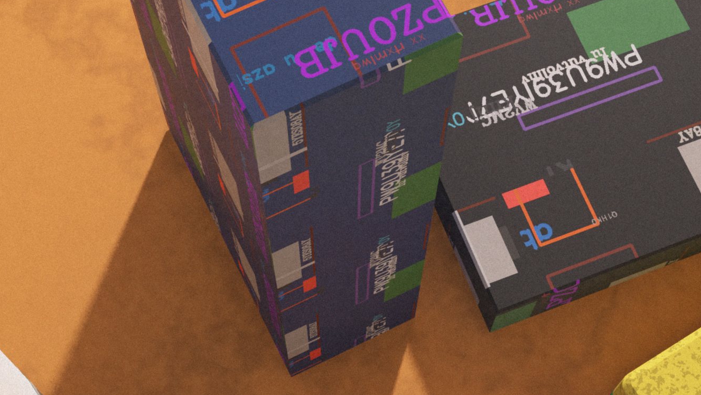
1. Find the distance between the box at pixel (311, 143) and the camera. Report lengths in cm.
24.1
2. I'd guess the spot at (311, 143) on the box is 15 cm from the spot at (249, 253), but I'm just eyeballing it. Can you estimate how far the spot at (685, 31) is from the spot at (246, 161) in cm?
19.9
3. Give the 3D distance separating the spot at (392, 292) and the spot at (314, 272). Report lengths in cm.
5.2
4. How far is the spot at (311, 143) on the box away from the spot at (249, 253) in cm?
10.1
